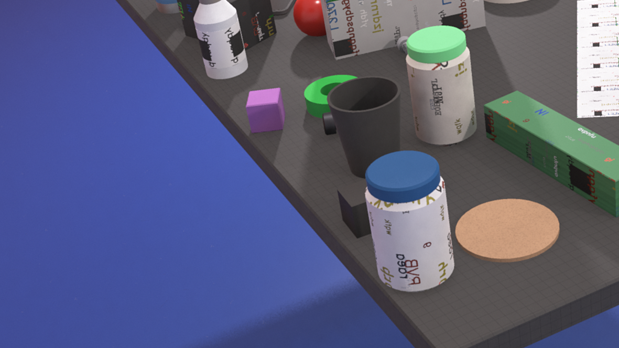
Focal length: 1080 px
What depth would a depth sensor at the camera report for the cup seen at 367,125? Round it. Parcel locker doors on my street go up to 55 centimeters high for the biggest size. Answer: 107 centimeters
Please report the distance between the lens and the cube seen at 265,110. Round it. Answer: 121 centimeters
